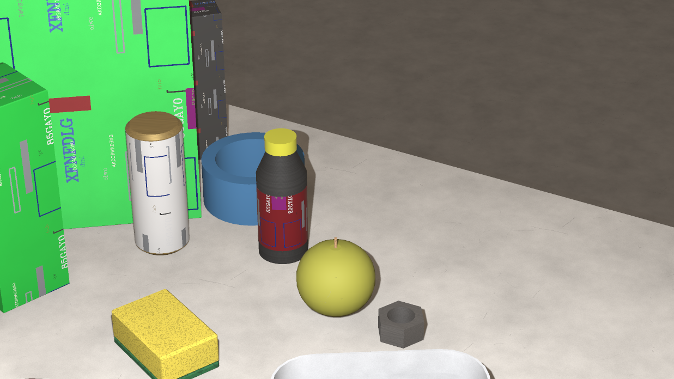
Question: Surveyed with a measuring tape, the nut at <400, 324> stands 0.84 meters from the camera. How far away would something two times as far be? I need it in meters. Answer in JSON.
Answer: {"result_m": 1.68}

